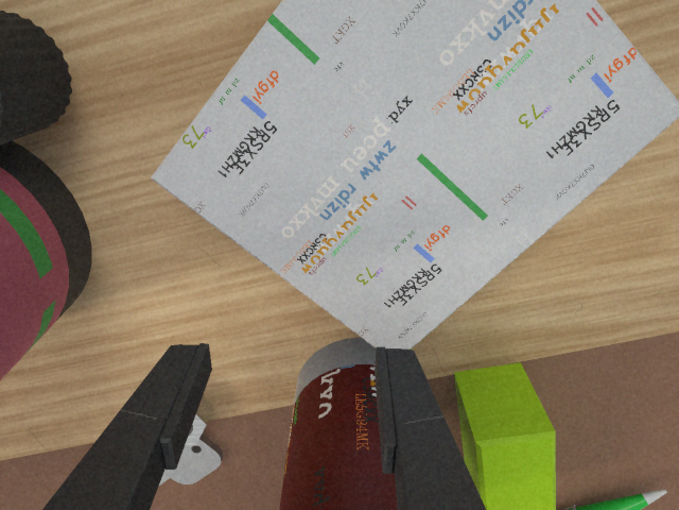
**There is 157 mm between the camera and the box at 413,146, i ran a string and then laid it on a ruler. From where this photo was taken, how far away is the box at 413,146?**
157 mm

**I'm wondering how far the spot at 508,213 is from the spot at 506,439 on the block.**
about 87 mm

